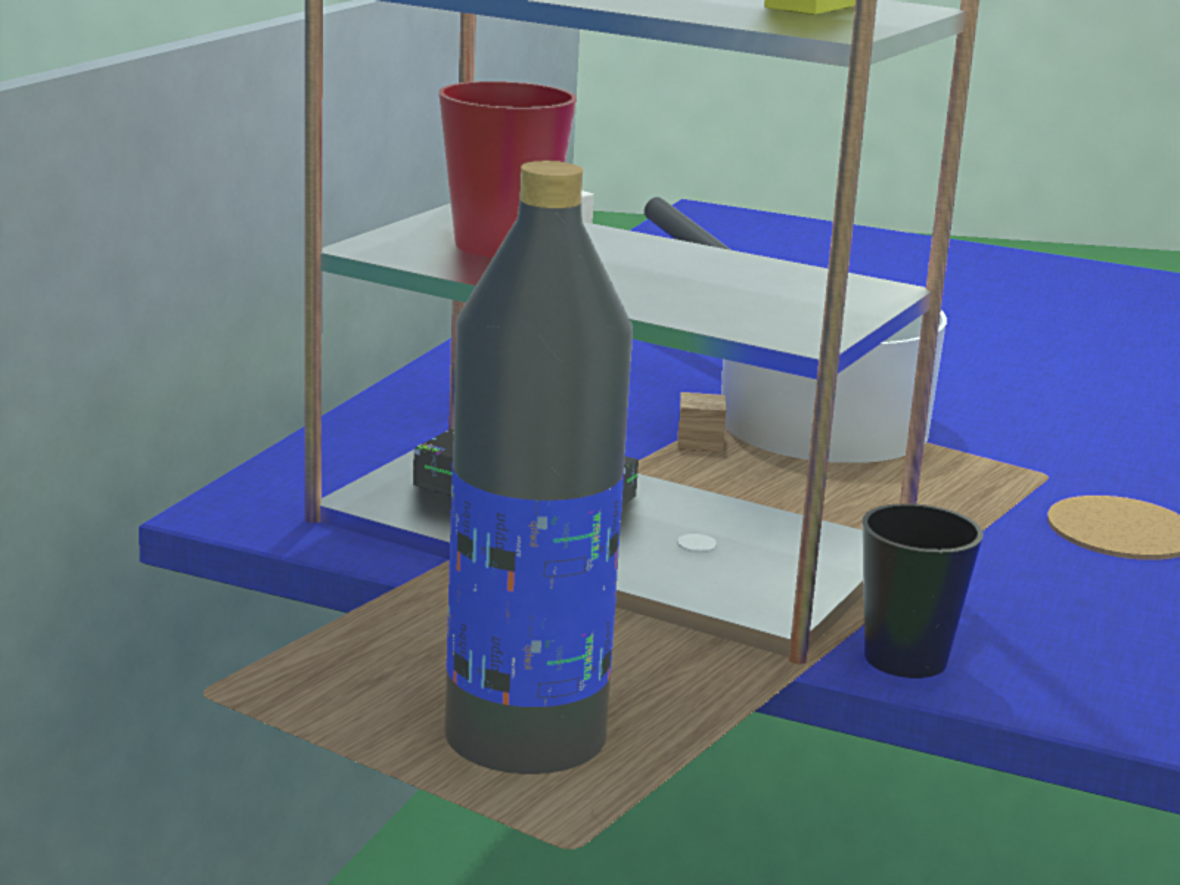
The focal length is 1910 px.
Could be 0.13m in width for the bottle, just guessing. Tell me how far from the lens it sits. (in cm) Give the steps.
Actual size ≈ 8.5 cm
Edges: (453, 465), (623, 470)
Size in the image = √((623 − 453)² + (470 − 465)²) = 170 px
Distance = focal length × actual size / size in the image = 1910 × 8.5 / 170 = 95.5 cm
